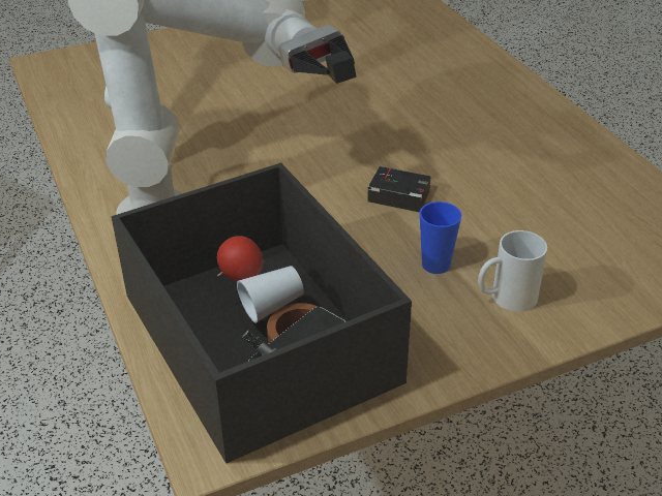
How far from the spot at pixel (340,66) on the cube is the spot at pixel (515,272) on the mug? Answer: 0.43 meters
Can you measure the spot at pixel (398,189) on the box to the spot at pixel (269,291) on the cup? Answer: 0.42 meters
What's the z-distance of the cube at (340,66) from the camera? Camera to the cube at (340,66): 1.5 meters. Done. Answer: 1.5 meters
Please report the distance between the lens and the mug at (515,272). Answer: 1.5 meters
